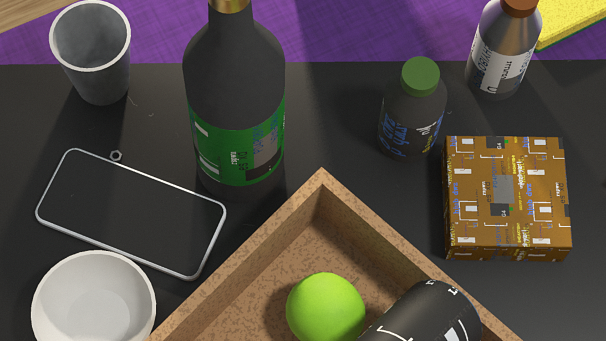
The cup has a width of 66 mm.
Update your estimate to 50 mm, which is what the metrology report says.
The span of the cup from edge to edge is 50 mm.
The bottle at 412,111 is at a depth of 751 mm.
